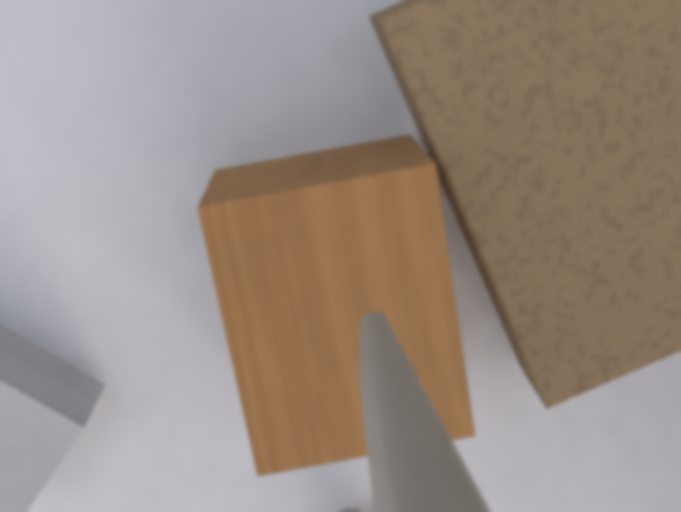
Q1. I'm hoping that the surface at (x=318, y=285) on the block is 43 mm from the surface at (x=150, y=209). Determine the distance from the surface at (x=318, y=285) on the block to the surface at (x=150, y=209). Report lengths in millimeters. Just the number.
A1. 58

